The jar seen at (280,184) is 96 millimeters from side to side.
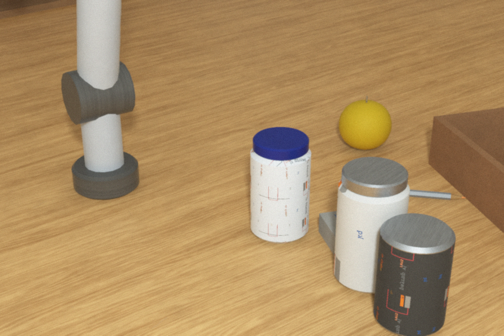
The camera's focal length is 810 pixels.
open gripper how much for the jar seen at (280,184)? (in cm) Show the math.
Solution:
Real span ≈ 9.6 cm (as stated)
No estimate is needed, so the answer is 9.6 cm.
